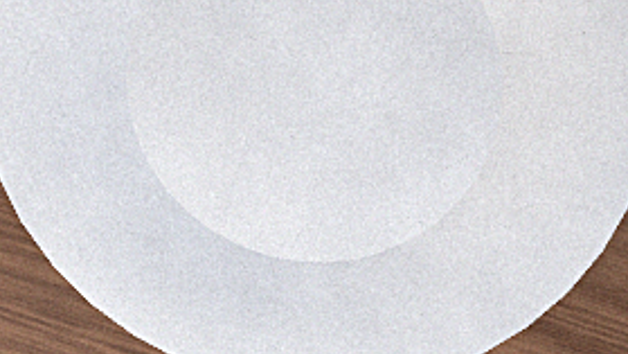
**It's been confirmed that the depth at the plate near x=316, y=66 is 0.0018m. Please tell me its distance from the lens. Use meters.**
About 0.324m, going by the photo. Is 0.0018m a typo?

